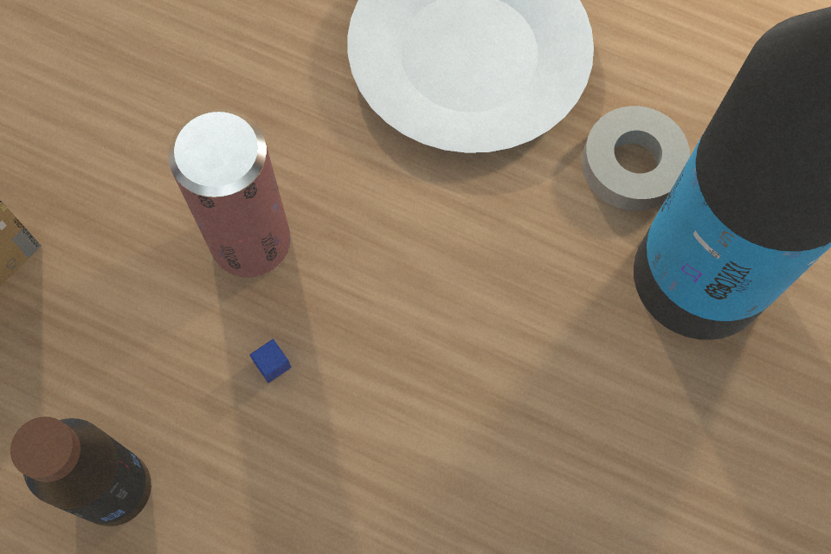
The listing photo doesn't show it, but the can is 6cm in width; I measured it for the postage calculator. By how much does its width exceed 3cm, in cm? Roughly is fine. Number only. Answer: 3
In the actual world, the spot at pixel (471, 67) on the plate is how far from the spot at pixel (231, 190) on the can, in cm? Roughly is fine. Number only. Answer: 28
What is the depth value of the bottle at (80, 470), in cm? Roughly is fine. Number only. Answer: 60
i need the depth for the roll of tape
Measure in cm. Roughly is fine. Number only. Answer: 80
